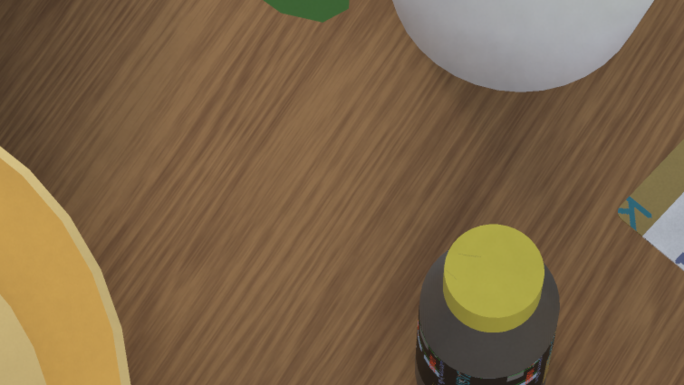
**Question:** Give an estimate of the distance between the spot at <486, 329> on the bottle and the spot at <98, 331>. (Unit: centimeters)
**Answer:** approx. 12.7 cm

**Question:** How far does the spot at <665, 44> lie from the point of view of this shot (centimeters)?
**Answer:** approx. 103 cm

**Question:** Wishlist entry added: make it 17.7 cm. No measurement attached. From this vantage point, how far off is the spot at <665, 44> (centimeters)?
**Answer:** approx. 103 cm

